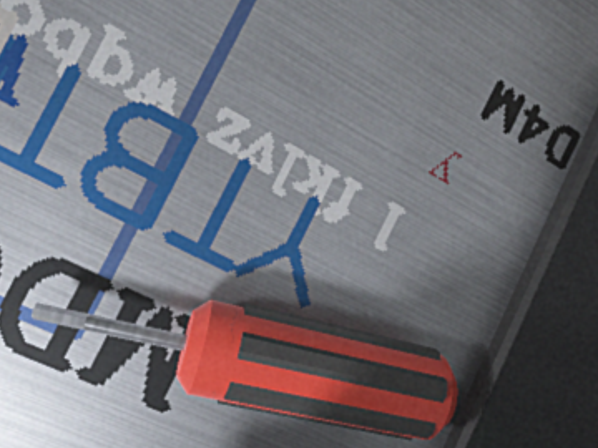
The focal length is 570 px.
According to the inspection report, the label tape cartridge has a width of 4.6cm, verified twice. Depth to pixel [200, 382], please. around 11.3cm
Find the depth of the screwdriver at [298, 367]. around 11.5cm
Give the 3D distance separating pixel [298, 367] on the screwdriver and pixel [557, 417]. around 7.6cm
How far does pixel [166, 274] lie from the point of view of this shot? around 13.1cm
